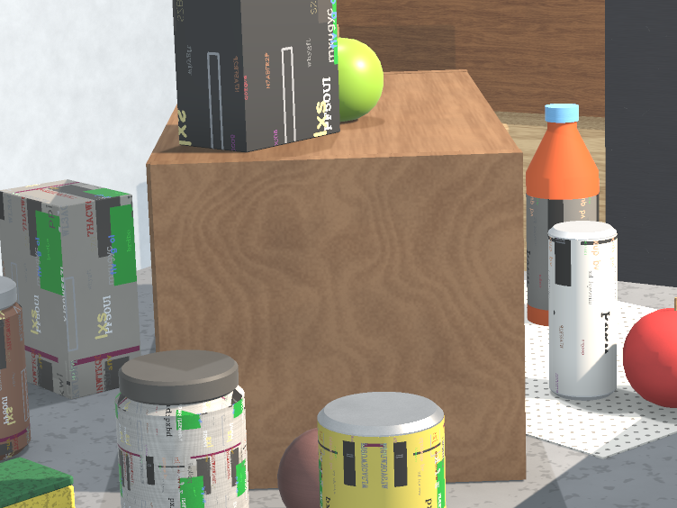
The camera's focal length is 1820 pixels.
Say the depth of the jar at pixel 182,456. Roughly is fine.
~111 cm
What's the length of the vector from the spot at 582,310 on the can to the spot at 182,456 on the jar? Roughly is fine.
~42 cm
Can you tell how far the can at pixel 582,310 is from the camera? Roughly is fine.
~140 cm
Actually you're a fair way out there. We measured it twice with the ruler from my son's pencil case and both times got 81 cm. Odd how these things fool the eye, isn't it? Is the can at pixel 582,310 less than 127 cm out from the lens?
yes
